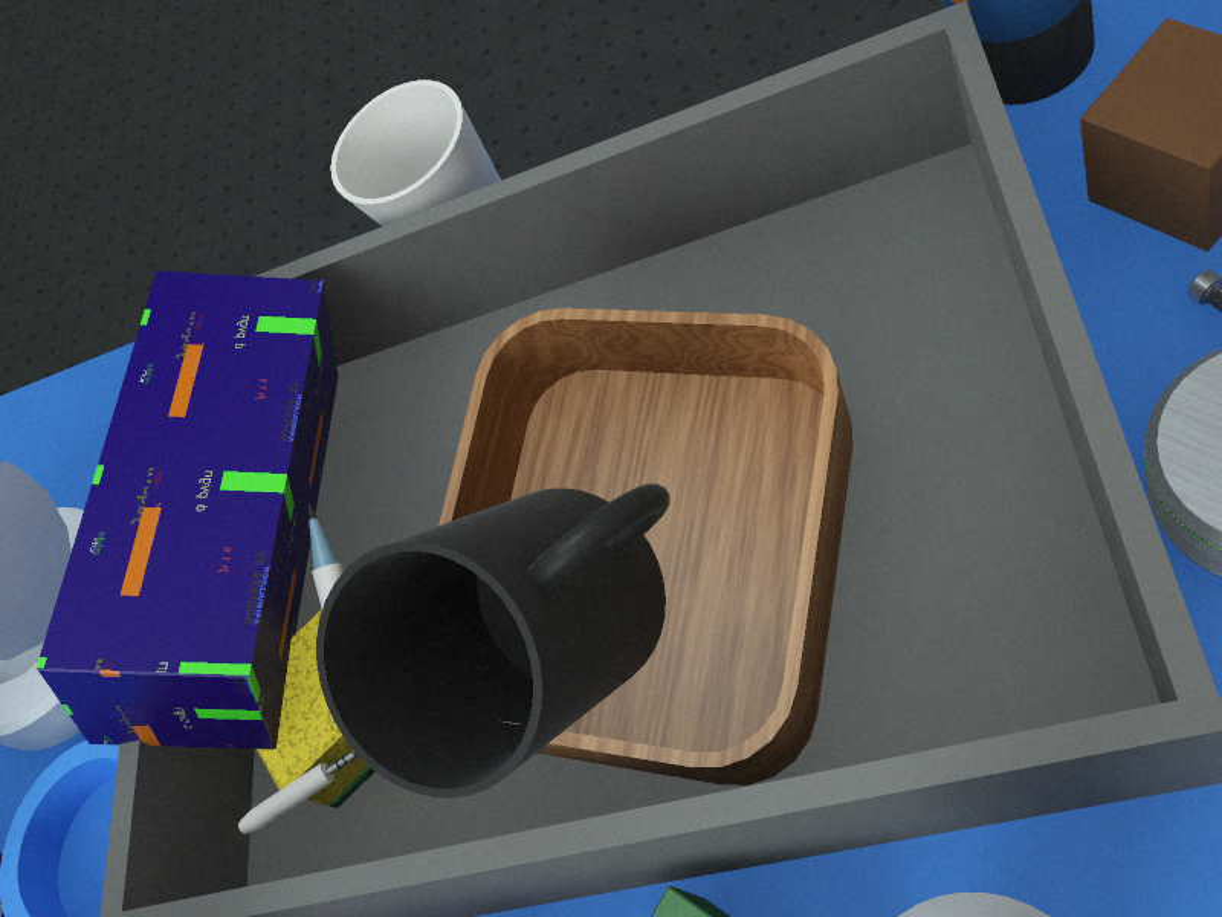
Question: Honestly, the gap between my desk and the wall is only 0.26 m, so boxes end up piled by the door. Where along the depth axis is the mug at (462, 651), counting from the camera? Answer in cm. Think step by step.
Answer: Actual size ~ 12.6 cm
Edge pixels: (327, 705), (664, 586)
Size in the image = sqrt((664 - 327)**2 + (705 - 586)**2) = 357 px
Focal length ~ 1180 px
Depth = focal length * actual size / size in the image = 1180 * 12.6 / 357 = 41.6 cm
